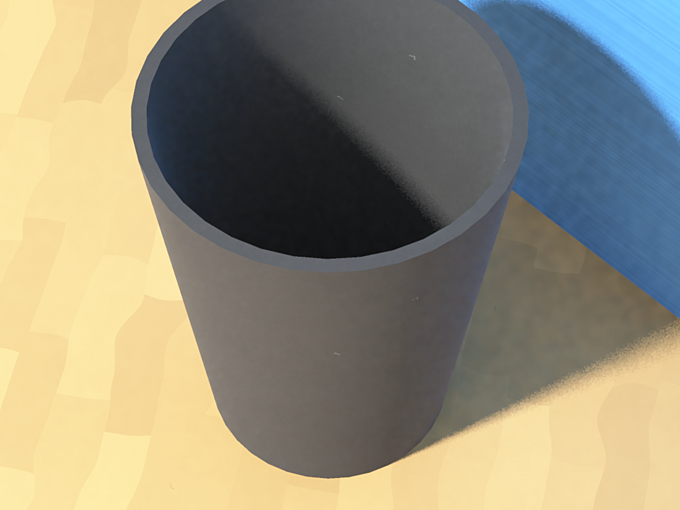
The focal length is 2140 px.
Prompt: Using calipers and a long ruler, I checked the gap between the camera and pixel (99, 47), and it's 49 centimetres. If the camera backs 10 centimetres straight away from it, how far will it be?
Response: 59 centimetres

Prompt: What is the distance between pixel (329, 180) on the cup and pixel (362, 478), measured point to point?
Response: 5.9 centimetres

